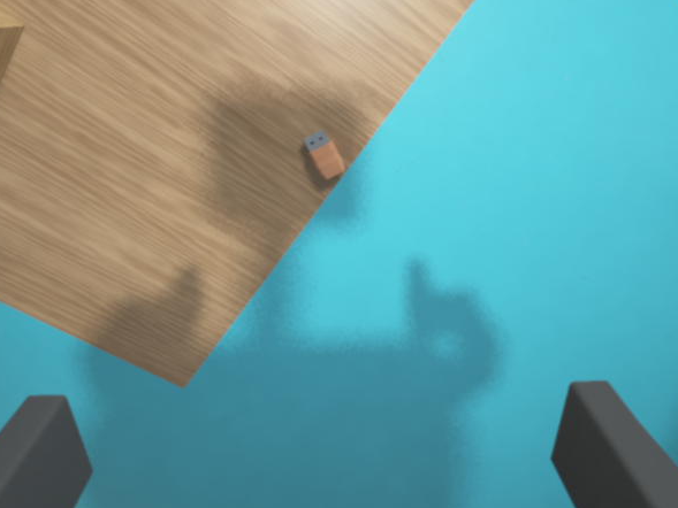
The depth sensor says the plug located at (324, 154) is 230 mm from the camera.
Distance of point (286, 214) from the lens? Measured from the camera, point (286, 214) is 253 mm away.
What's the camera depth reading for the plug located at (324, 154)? The camera is separated from the plug located at (324, 154) by 230 mm.
